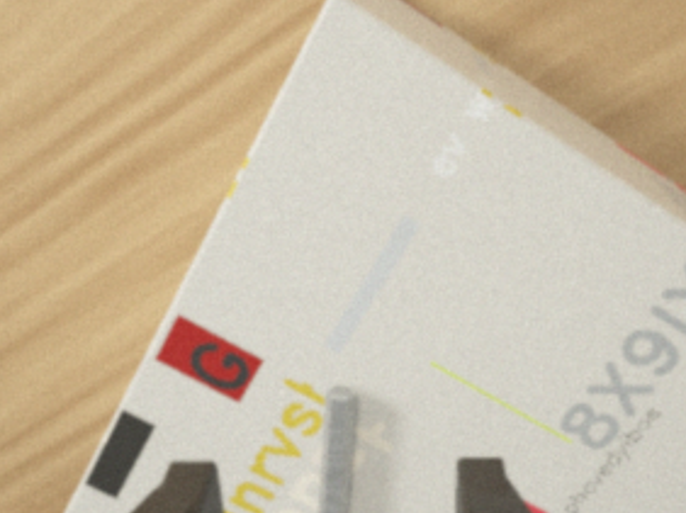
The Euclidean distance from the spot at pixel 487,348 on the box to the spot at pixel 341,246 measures 37 millimeters.
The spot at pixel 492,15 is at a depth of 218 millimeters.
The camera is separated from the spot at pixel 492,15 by 218 millimeters.
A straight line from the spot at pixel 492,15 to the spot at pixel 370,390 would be 105 millimeters long.
